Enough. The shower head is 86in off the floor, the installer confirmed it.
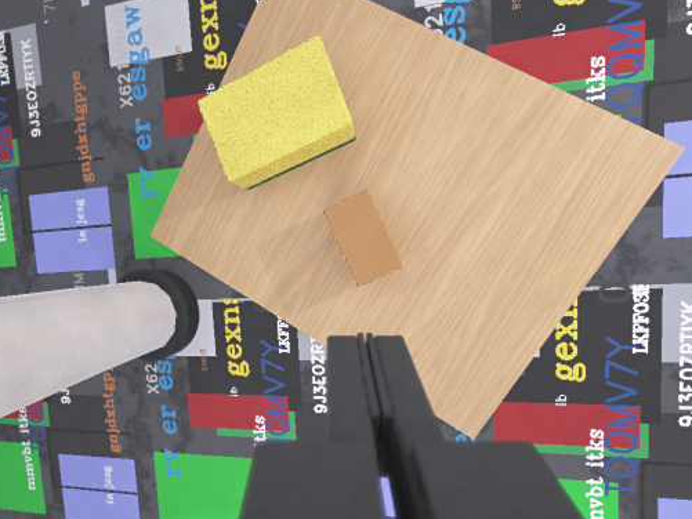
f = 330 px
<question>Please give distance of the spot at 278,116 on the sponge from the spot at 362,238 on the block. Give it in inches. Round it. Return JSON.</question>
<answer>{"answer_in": 5}</answer>
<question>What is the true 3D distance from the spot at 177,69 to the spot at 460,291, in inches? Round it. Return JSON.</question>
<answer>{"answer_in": 13}</answer>
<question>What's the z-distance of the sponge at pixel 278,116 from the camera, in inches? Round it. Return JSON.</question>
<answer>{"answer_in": 10}</answer>
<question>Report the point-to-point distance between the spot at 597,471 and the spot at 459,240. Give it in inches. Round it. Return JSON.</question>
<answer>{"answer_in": 9}</answer>
